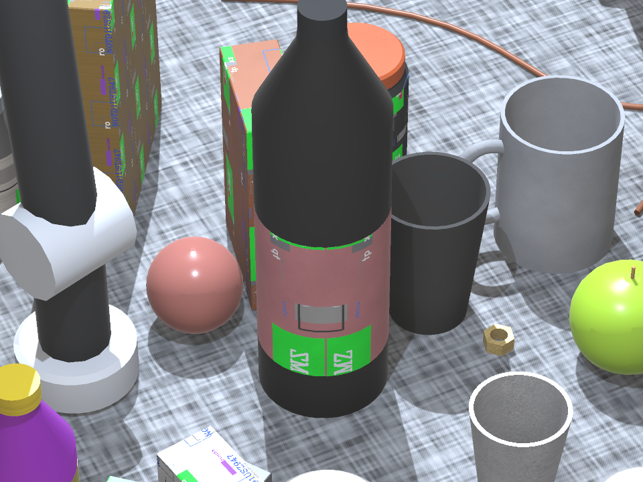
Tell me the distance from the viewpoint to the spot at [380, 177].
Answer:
about 1.54 m
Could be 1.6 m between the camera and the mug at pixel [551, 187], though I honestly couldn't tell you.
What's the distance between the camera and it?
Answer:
about 1.71 m
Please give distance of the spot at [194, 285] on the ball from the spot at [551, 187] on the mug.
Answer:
about 0.26 m
